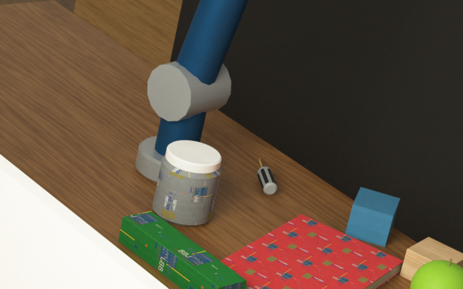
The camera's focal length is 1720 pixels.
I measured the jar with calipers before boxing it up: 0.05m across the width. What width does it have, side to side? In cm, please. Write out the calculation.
True size = 5.0 cm (as stated)
Answer: 5.0 cm
